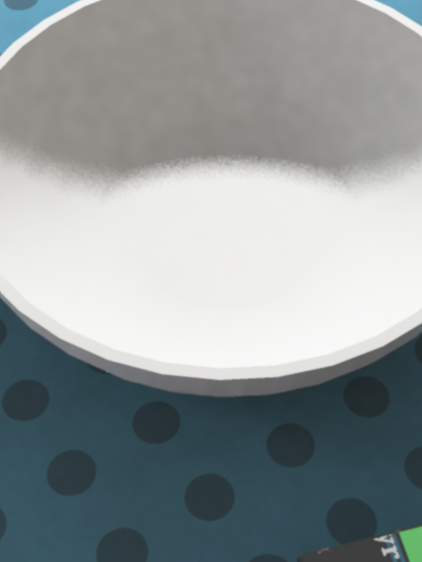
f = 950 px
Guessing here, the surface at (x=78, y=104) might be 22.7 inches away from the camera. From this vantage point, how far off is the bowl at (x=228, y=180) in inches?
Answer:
11.4 inches
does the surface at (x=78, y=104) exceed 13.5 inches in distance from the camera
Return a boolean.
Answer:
false
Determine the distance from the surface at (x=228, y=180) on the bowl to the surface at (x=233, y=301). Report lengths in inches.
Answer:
1.8 inches
